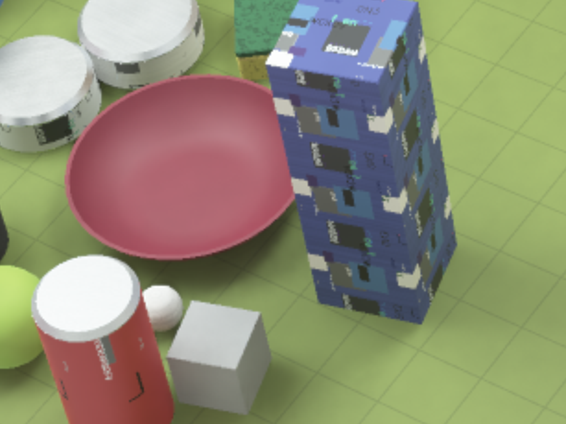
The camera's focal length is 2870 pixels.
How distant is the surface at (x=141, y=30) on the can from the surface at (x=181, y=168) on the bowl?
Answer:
0.11 metres
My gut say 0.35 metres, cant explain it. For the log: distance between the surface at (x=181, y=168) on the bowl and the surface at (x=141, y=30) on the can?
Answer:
0.11 metres
